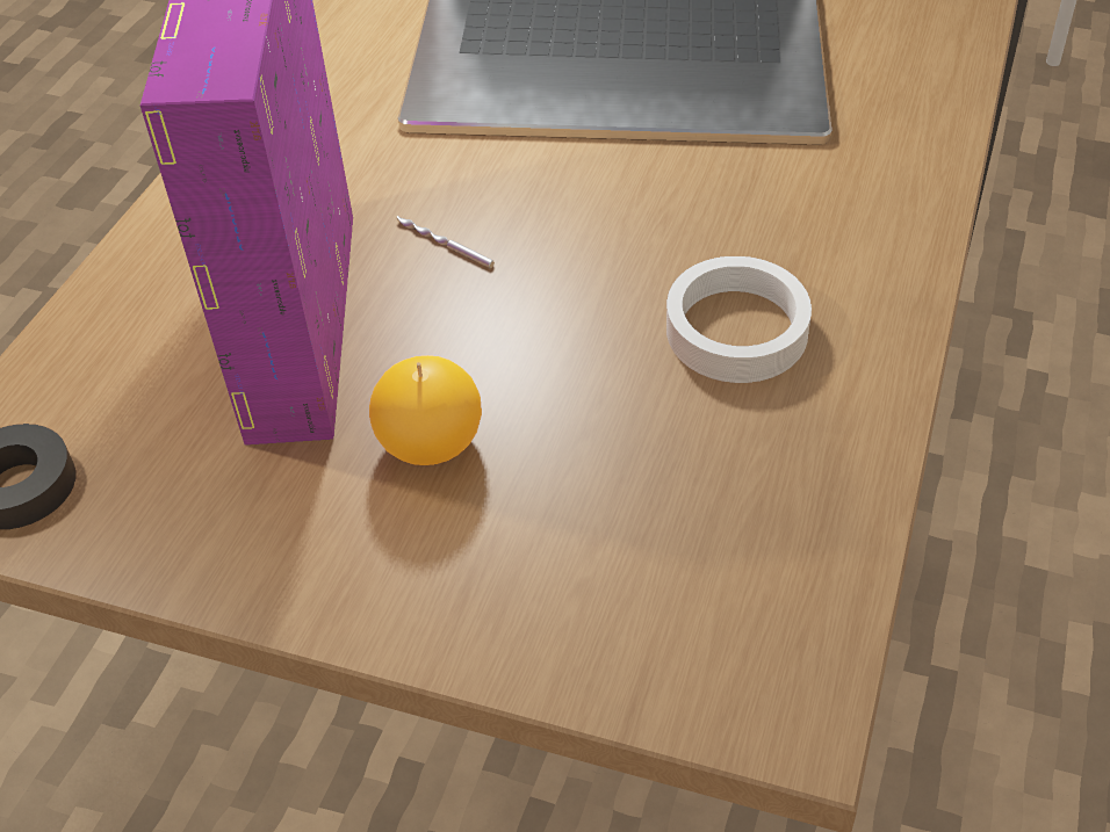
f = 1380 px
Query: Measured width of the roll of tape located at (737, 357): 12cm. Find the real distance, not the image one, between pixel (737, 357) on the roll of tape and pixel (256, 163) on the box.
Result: 41.8cm
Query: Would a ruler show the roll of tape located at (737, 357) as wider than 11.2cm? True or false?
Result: true
